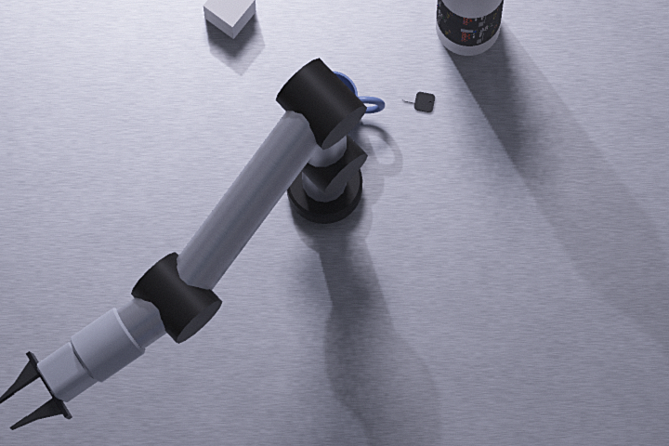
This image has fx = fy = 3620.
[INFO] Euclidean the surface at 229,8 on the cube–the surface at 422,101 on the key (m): 0.29
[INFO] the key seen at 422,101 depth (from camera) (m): 4.89
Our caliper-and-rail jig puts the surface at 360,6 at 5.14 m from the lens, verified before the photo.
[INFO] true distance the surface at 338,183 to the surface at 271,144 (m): 0.25
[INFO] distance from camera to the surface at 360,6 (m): 5.14
